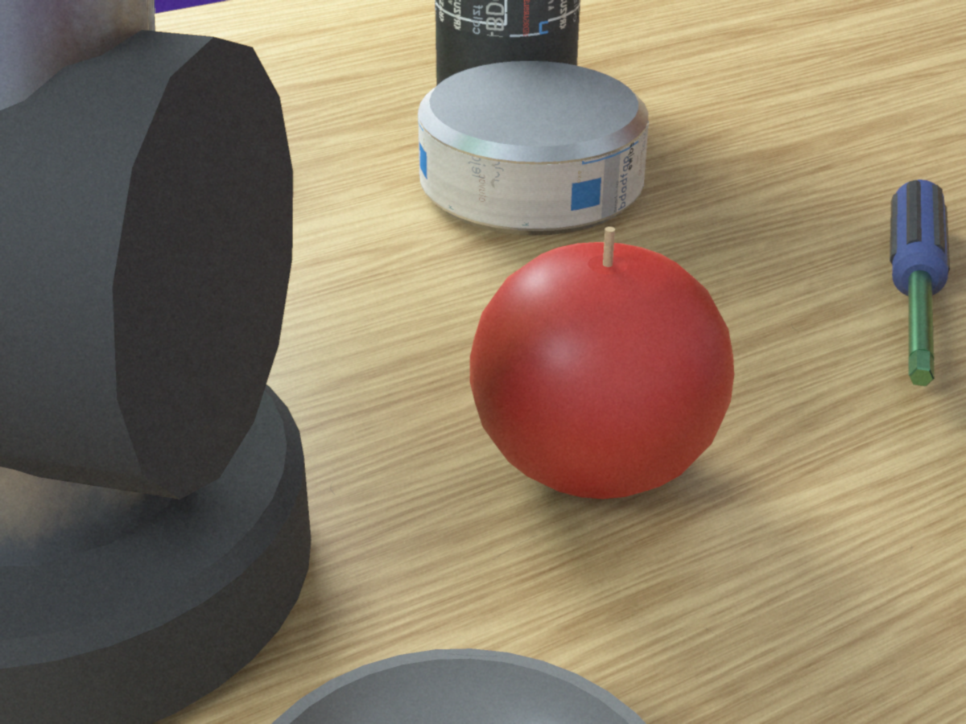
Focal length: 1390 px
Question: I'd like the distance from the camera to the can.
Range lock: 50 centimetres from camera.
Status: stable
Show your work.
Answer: Depth = 50.0 cm (given)
So the depth is 50.0 cm.
